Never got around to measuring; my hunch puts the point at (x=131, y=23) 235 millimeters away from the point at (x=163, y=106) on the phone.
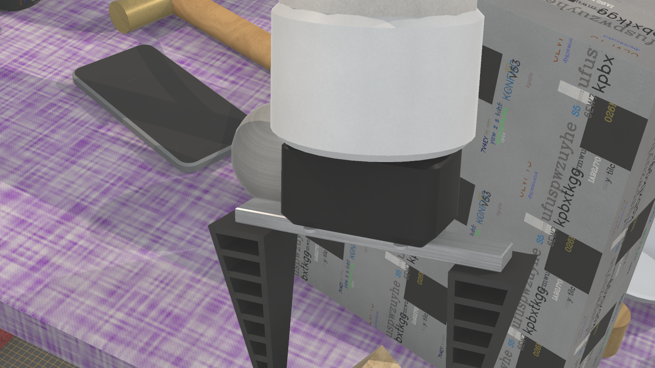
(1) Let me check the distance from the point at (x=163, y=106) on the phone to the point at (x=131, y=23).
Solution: Approximately 111 millimeters.
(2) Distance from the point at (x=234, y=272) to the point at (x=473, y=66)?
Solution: Approximately 120 millimeters.
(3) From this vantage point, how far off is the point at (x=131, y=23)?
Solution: Approximately 742 millimeters.
